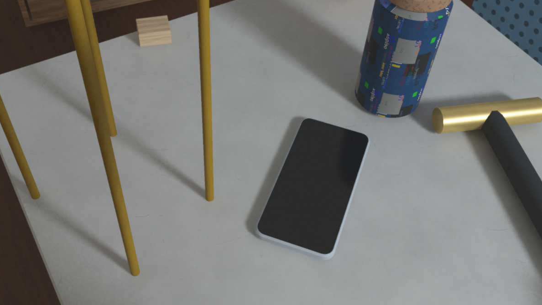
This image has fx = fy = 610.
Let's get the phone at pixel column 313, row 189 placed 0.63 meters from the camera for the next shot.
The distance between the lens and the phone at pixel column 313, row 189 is 0.56 meters.
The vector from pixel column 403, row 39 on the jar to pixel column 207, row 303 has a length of 0.29 meters.
